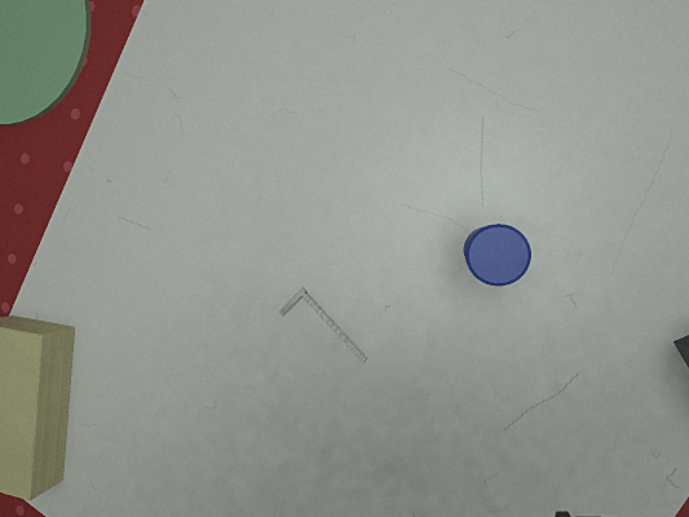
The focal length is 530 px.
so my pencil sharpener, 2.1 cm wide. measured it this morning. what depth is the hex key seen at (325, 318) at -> about 25 cm
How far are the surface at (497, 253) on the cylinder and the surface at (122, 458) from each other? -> about 22 cm
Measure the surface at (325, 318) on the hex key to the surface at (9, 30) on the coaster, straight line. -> about 23 cm
